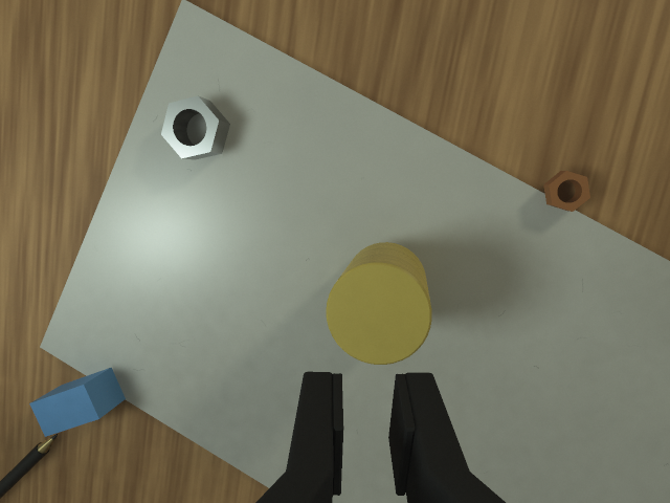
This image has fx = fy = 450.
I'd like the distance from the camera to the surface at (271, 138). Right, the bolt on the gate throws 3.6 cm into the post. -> 27.2 cm
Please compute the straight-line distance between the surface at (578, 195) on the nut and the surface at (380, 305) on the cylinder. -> 12.9 cm
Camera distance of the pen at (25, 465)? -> 33 cm
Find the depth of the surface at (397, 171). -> 26.3 cm
